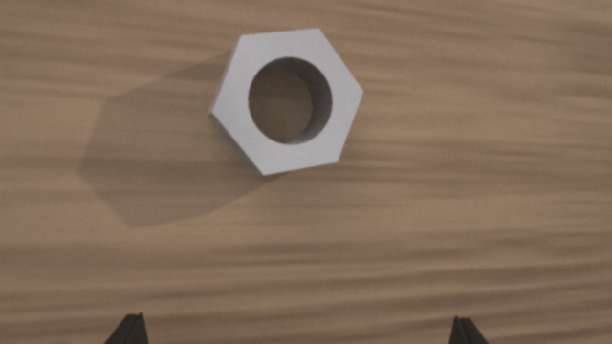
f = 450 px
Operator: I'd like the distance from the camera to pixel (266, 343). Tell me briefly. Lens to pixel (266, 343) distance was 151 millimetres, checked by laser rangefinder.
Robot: I'll go with the given 151 millimetres.
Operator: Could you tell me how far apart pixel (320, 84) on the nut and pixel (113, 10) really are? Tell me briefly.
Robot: I get 64 millimetres.
